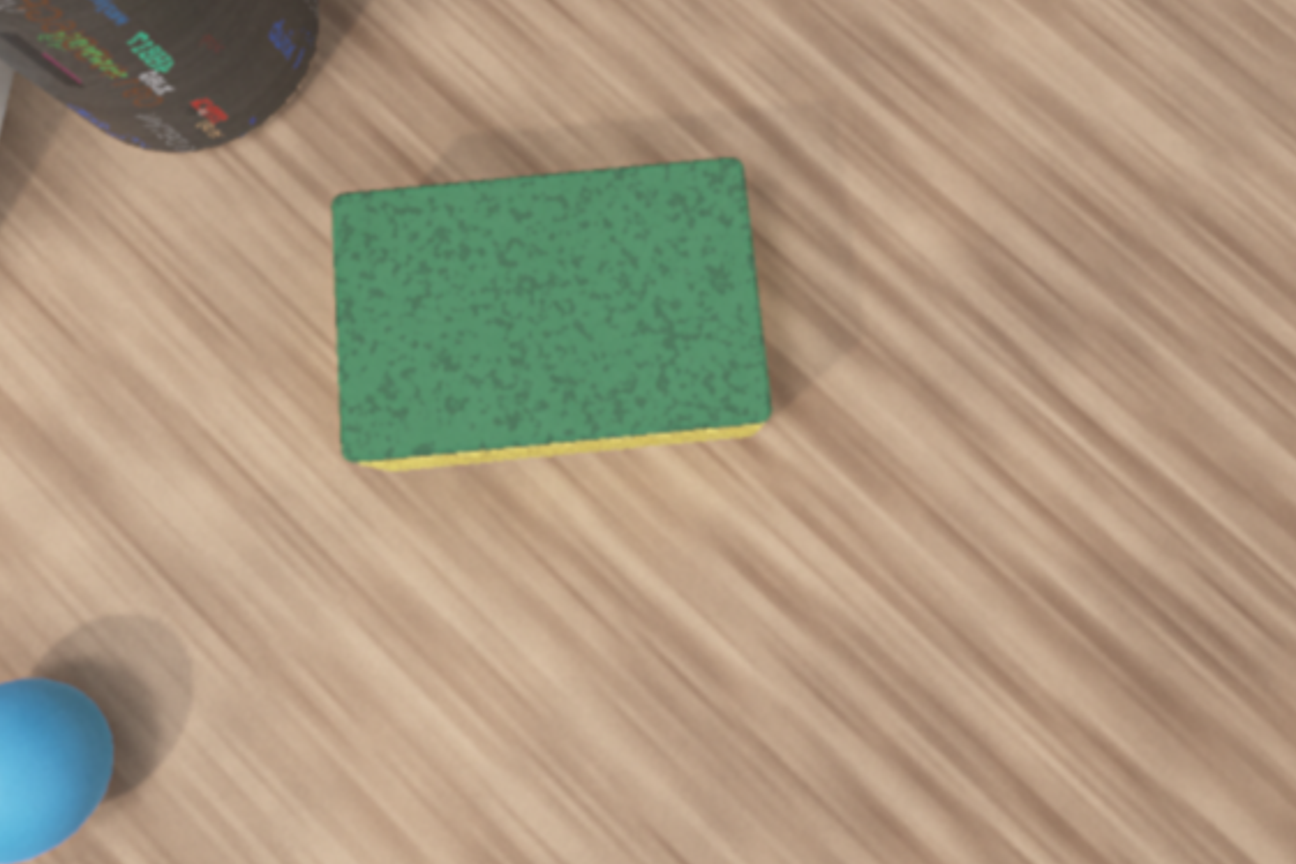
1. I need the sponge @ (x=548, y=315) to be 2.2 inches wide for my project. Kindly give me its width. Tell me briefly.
Looks like 2.6 inches.
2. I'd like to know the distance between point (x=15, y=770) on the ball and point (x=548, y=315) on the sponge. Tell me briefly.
5.9 inches or so.
